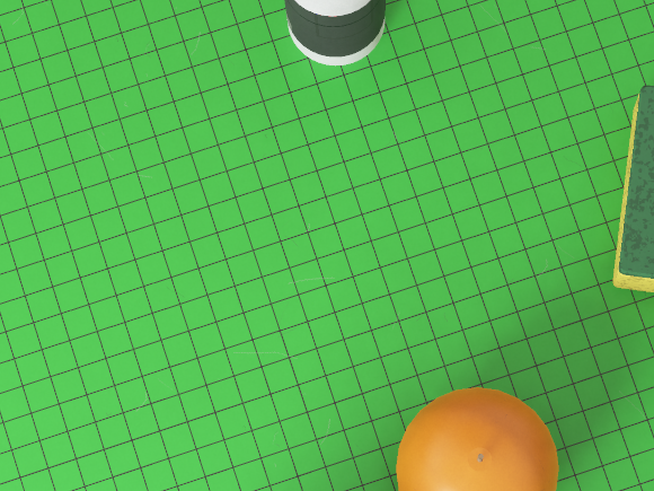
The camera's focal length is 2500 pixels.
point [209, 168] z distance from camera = 122.4 cm.
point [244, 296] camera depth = 121 cm.
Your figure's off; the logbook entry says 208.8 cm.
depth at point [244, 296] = 208.8 cm.
